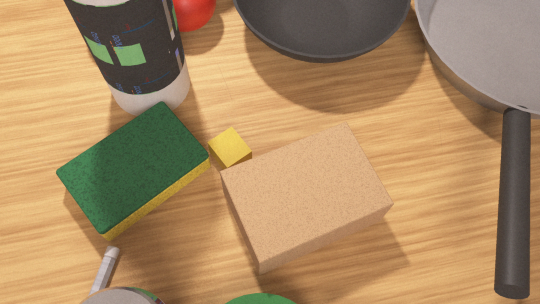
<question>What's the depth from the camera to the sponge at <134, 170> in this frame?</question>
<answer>15.4 inches</answer>
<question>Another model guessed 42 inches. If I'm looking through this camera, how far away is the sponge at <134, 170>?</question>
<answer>15.4 inches</answer>
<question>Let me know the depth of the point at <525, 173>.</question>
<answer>14.5 inches</answer>
